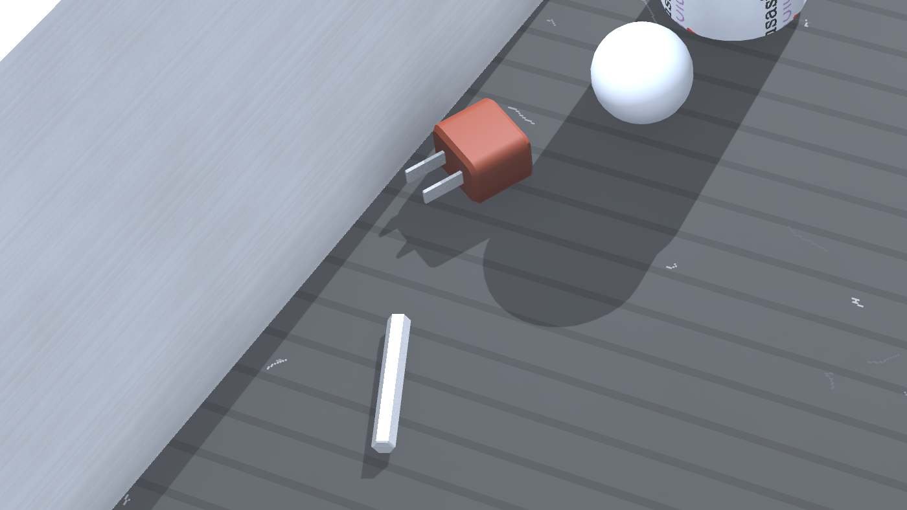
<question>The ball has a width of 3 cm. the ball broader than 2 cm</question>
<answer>yes</answer>
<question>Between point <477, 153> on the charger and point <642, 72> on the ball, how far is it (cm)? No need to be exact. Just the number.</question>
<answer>5</answer>
